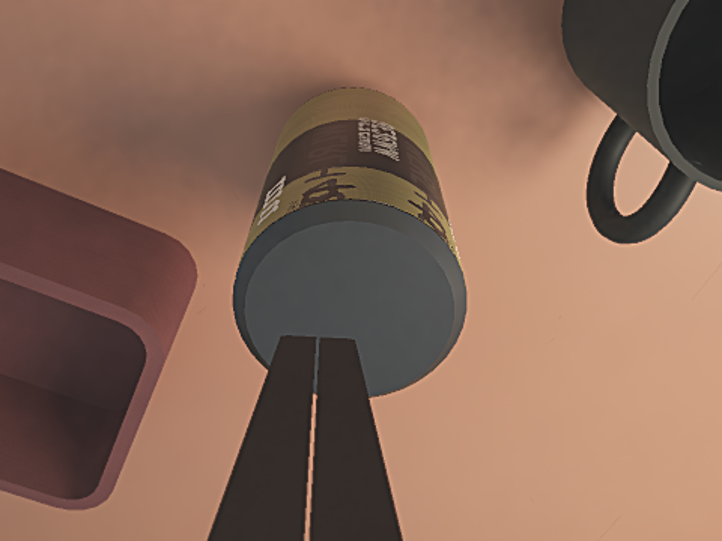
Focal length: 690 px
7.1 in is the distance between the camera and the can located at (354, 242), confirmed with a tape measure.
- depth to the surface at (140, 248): 11.7 in.
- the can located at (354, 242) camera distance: 7.1 in.
